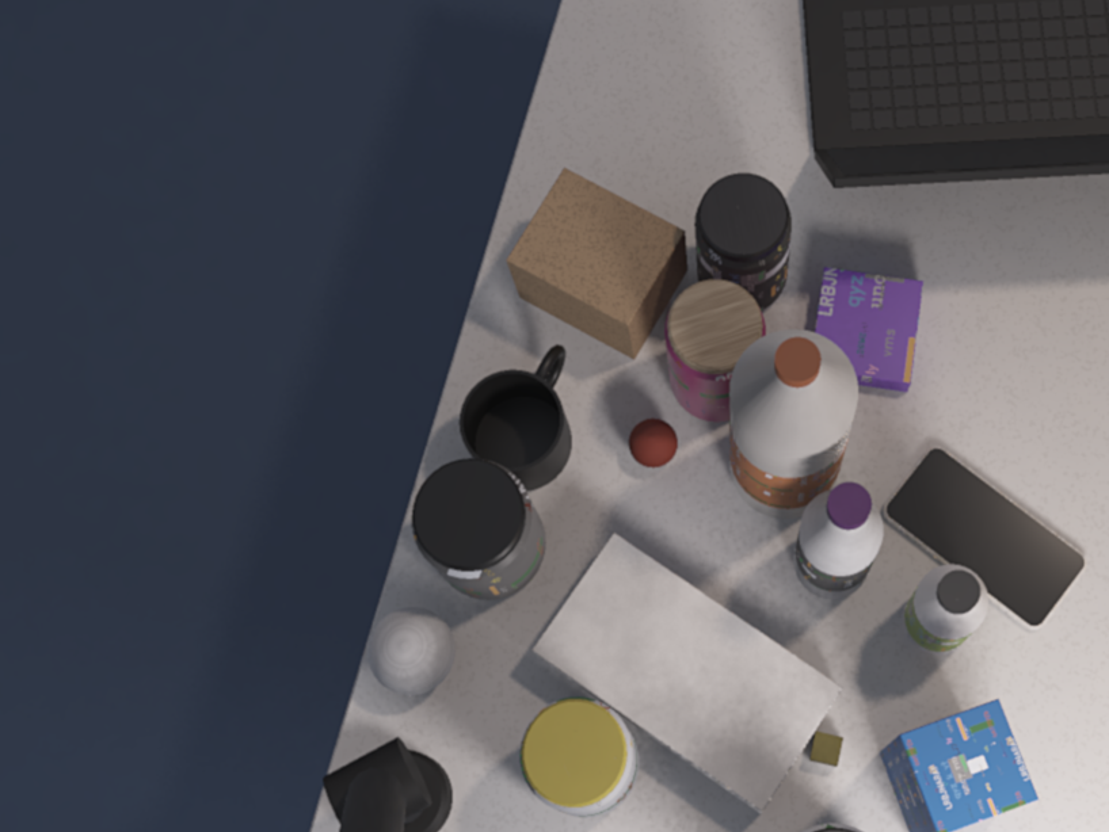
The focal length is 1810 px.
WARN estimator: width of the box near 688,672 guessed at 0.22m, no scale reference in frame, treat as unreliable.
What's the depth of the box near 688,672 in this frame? approx. 1.36m
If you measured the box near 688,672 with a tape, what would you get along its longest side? approx. 0.21m
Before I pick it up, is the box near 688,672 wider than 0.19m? no
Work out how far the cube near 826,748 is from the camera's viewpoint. approx. 1.37m
